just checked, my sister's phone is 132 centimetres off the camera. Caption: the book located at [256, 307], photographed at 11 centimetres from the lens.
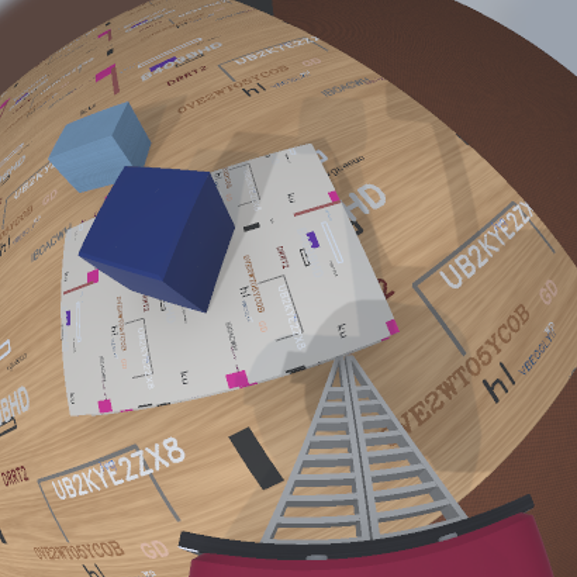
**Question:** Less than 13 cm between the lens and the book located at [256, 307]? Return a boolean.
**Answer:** true

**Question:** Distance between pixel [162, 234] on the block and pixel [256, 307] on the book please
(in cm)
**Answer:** 4.5 cm

